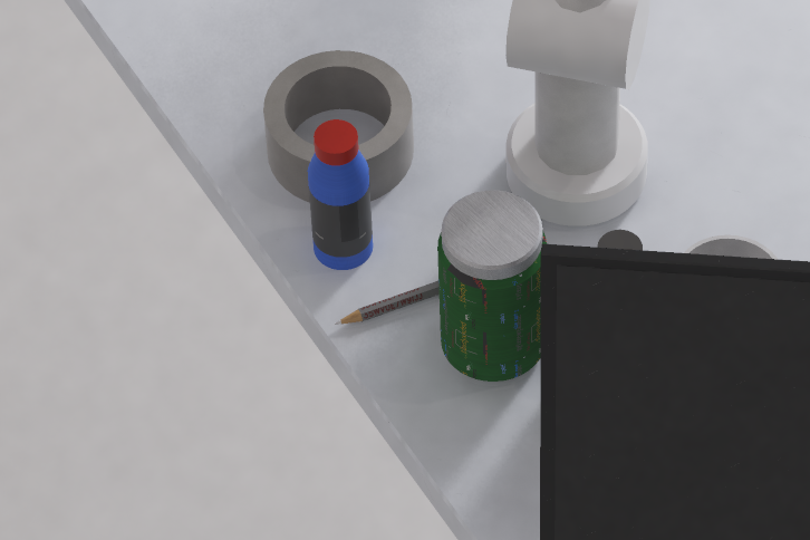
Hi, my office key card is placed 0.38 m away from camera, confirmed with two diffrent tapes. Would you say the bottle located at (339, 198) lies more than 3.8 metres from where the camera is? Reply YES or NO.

NO

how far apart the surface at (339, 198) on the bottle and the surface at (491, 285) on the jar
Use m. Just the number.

0.15

